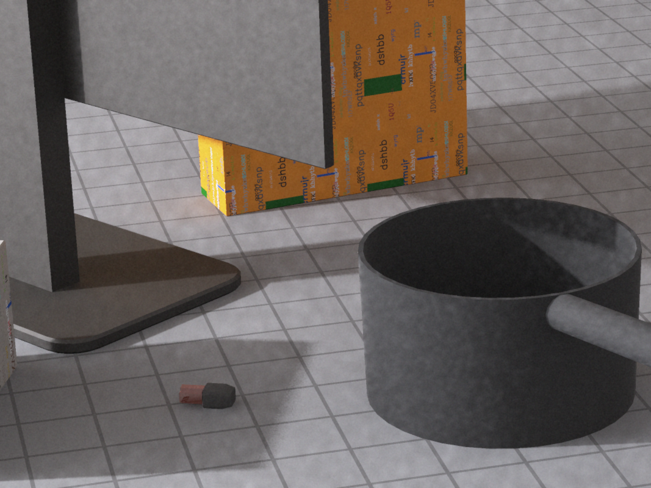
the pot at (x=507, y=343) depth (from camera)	4.1 feet
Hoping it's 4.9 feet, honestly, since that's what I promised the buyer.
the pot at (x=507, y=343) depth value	4.1 feet
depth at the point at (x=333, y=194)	5.6 feet
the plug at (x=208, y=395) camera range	4.4 feet
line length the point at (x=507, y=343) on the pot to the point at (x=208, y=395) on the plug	0.7 feet
